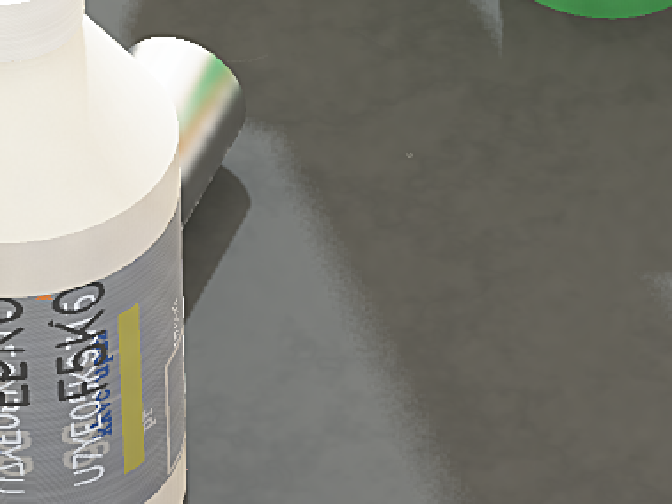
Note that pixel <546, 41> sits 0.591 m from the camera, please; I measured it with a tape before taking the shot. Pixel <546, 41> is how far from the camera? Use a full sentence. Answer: In camera coordinates, pixel <546, 41> has a depth of 0.591 m.
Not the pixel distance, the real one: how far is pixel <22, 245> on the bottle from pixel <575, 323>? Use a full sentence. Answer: Going straight from pixel <22, 245> on the bottle to pixel <575, 323> covers 0.133 m.
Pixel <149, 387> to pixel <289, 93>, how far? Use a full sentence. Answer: A straight line from pixel <149, 387> to pixel <289, 93> would be 0.126 m long.
